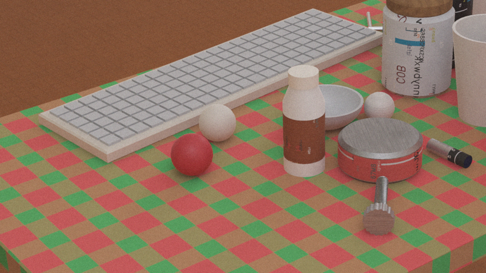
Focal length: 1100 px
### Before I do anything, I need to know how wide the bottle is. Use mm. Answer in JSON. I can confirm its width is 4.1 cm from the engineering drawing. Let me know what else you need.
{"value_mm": 41}

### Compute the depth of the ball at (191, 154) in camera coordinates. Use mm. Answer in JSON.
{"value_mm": 1084}

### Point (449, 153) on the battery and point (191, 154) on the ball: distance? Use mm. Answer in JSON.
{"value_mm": 260}

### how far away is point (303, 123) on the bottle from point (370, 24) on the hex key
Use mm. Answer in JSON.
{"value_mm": 401}

